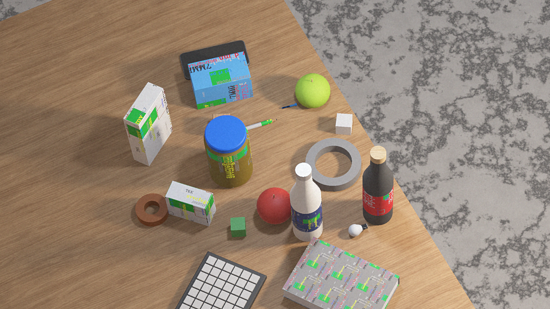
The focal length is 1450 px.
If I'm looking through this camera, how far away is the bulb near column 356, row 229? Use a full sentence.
The camera is separated from the bulb near column 356, row 229 by 2.87 meters.
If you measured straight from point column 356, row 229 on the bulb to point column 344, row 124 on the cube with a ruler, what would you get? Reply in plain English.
Straight-line distance, point column 356, row 229 on the bulb to point column 344, row 124 on the cube: 0.24 meters.
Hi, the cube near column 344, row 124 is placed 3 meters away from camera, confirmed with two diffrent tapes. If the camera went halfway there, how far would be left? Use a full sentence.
That comes to 1.5 meters.
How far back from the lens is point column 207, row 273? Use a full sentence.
Point column 207, row 273 sits 2.86 meters from the camera.
